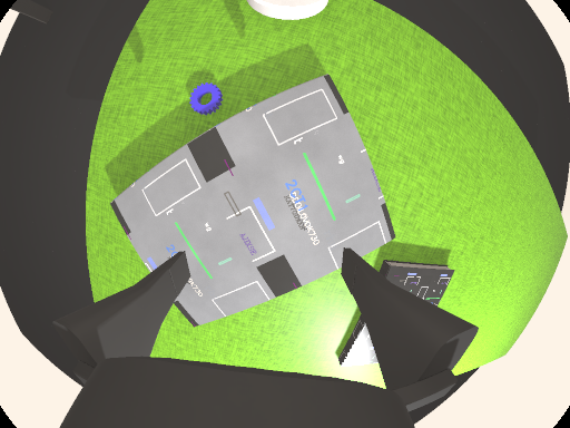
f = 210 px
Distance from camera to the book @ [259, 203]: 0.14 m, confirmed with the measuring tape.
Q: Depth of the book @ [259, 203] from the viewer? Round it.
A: 0.14 m
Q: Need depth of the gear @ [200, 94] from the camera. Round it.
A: 0.13 m
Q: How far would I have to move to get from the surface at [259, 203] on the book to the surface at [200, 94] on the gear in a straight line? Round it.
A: 0.09 m
